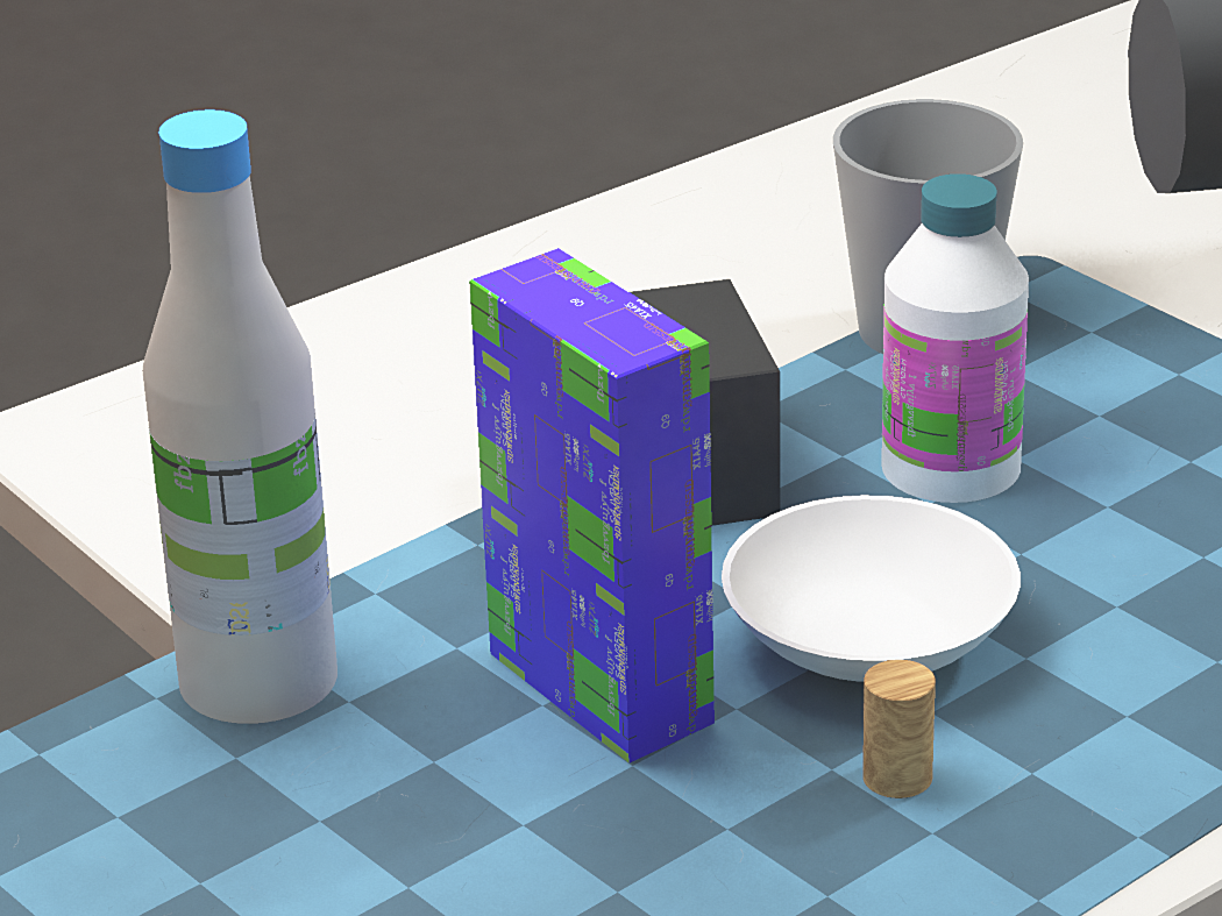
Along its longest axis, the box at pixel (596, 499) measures 17.9 cm.
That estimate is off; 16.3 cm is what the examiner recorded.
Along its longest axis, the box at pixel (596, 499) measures 16.3 cm.
